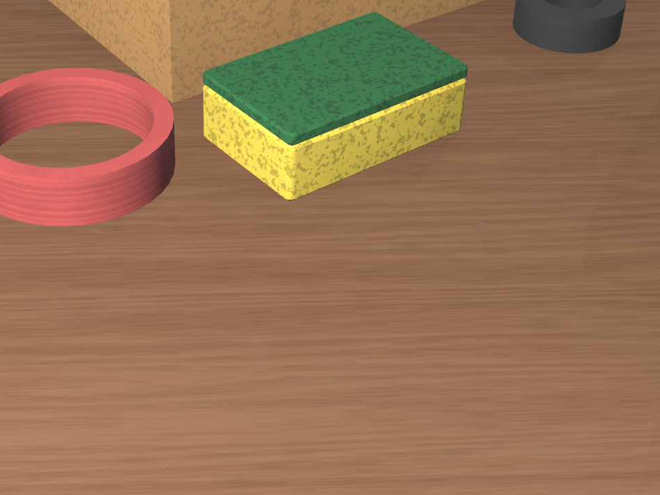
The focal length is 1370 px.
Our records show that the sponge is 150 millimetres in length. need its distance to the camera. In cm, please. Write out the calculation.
Real size = 15.0 cm (as stated)
Endpoints: (217, 146), (460, 61)
Apparent size = √((460 - 217)² + (146 - 61)²) = 257 px
Depth = focal length · real size / apparent size = 1370 · 15.0 / 257 = 80.0 cm
